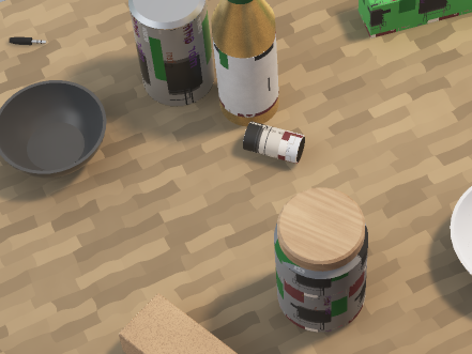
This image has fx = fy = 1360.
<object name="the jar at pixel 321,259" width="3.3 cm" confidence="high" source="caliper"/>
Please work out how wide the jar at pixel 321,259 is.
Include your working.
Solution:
Real size = 3.3 cm, as given
So the width is 3.3 cm.
